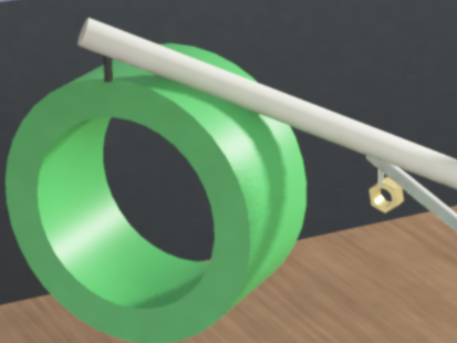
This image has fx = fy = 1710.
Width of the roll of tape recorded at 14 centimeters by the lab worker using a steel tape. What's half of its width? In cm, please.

7 centimeters

